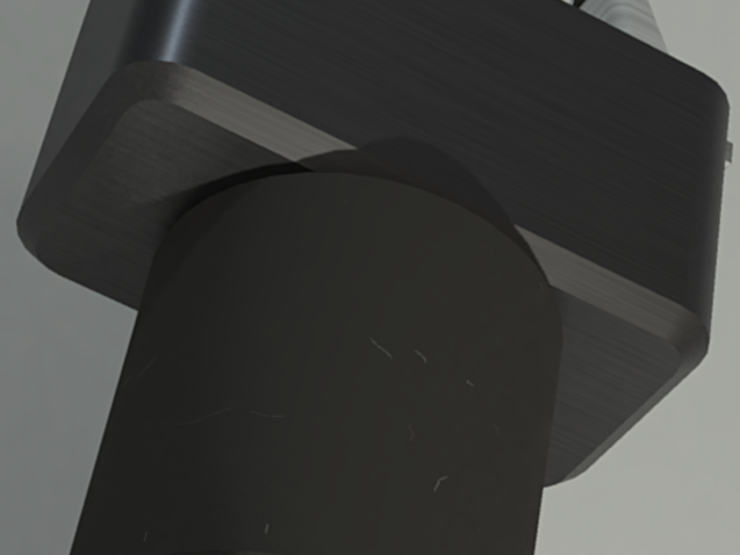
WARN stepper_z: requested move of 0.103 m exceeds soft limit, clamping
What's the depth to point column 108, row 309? 0.599 m.
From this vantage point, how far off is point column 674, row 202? 0.421 m.
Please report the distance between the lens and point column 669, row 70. 0.439 m.
